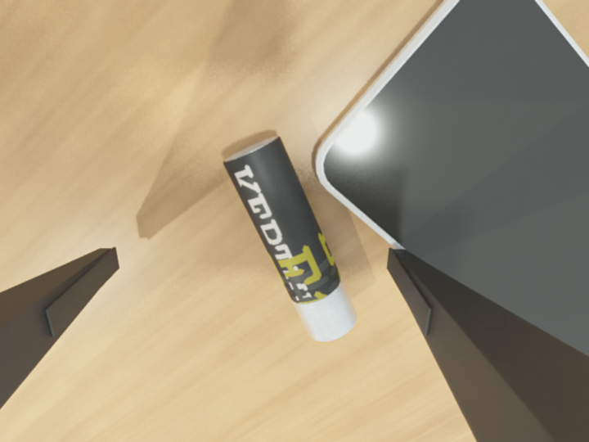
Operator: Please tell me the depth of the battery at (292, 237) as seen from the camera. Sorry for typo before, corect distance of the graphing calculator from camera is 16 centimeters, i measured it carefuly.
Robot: 10.1 centimeters
